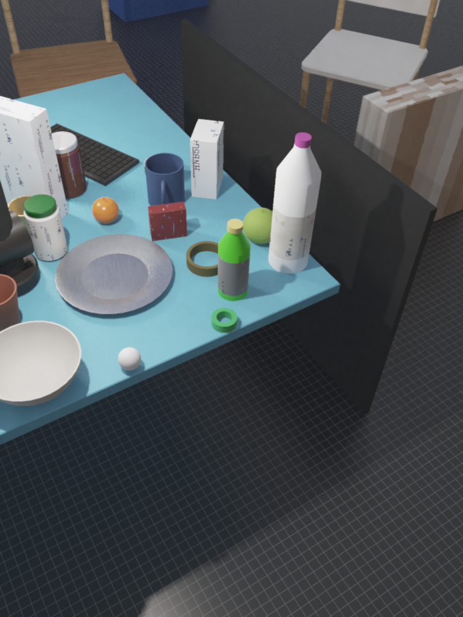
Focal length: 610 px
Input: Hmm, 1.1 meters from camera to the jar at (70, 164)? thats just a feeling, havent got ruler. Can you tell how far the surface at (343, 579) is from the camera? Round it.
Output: Close to 1.5 meters.
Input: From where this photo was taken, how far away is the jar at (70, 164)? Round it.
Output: 1.4 meters or so.
